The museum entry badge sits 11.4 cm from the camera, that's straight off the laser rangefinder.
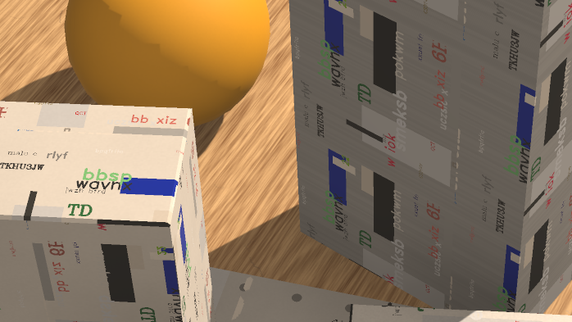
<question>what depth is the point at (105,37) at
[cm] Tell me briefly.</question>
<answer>Somewhere near 59.7 cm.</answer>
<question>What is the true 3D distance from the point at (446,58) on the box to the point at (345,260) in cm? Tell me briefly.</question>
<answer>My estimate is 12.6 cm.</answer>
